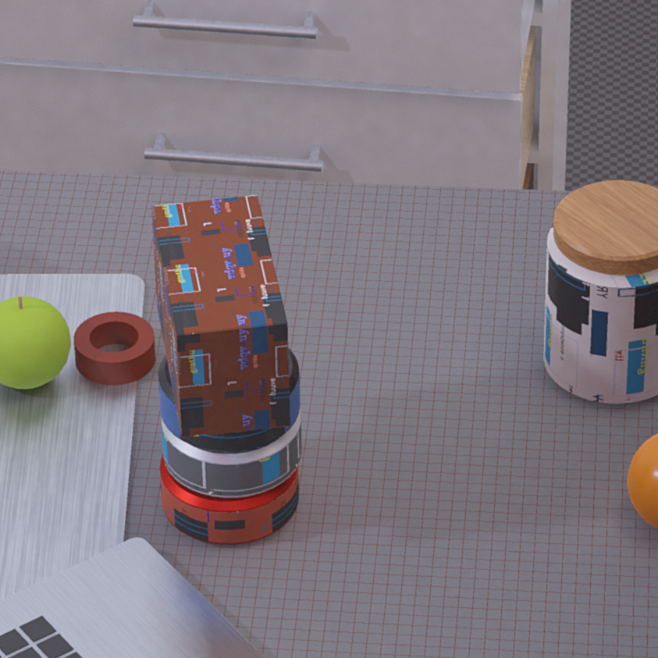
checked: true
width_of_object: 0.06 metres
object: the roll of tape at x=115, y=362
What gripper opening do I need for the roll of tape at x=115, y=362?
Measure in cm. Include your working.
Physical size ≈ 6.0 cm (your figure)
Answer: 6.0 cm
